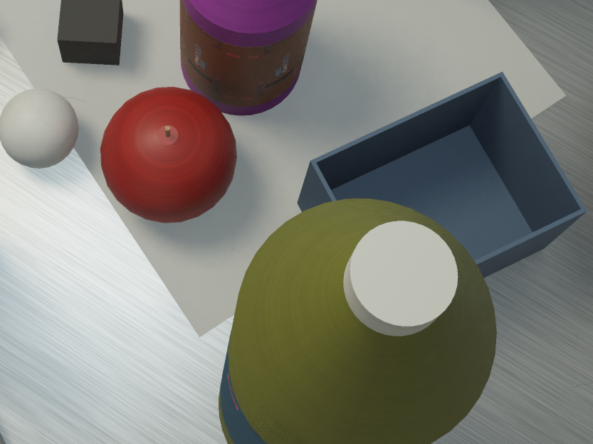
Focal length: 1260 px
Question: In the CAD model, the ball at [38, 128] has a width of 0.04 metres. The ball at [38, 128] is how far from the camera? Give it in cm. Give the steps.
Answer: True span ≈ 4.0 cm (as stated)
Endpoints: (5, 106), (71, 150)
Span in pixels = √((71 − 5)² + (150 − 106)²) = 79 px
Depth = focal length × true span / span in pixels = 1260 × 4.0 / 79 = 63.8 cm
